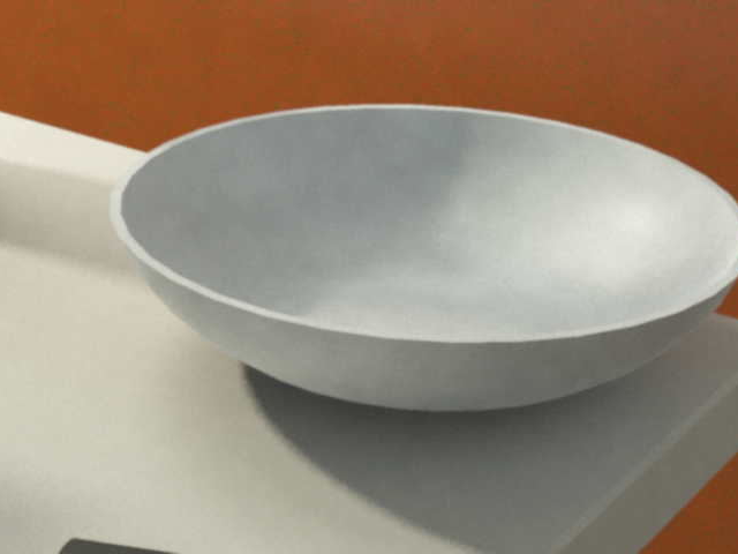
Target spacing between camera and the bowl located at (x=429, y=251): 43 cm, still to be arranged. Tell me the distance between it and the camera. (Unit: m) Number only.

0.574

